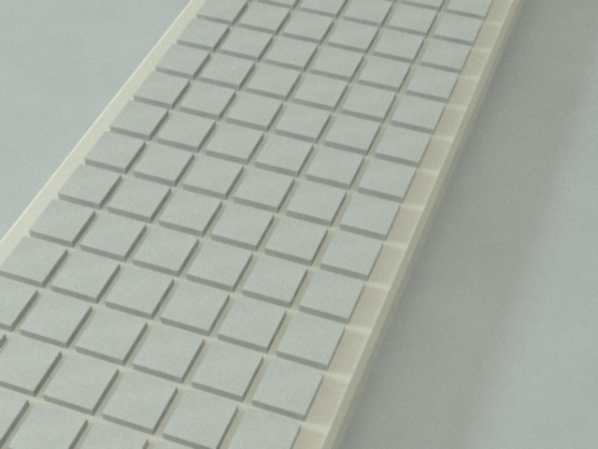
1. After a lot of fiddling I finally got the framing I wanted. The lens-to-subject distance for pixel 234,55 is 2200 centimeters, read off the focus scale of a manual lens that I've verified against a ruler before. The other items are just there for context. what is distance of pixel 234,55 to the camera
Roughly 43.8 centimeters. The 2200 centimeters figure must have the wrong number or unit.
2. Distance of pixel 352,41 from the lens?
44.1 centimeters
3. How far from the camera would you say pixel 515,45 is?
47.1 centimeters
